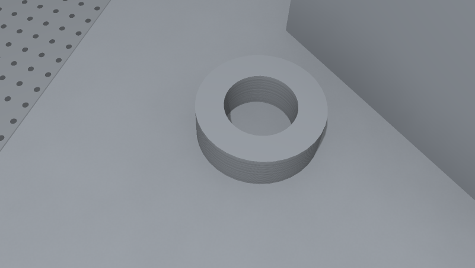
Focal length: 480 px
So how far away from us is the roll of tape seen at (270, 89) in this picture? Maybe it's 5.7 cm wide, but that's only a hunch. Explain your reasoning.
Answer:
True span ≈ 5.5 cm
Edge pixels: (195, 119), (326, 119)
Span in pixels = 326 − 195 = 131 px
Depth = focal length × true span / span in pixels = 480 × 5.5 / 131 = 20.2 cm
